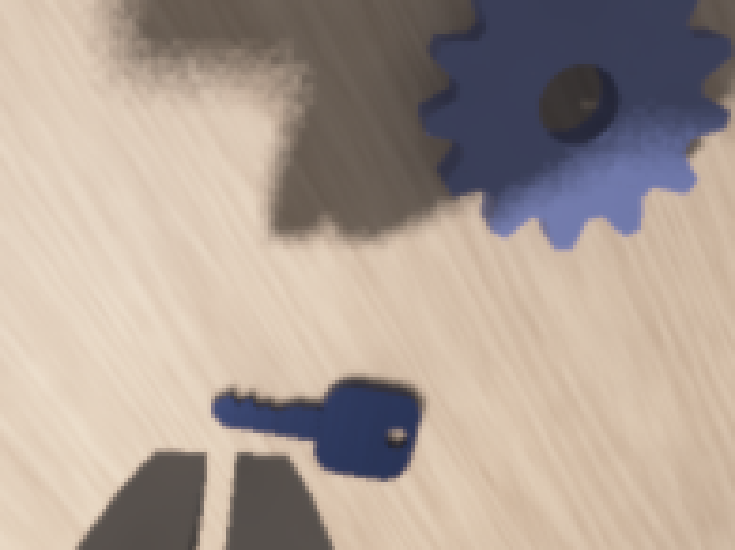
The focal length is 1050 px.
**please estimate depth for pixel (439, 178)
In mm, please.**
180 millimetres.

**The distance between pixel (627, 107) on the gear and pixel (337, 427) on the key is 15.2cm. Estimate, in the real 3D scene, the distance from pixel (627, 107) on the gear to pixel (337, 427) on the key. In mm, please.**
152 millimetres.

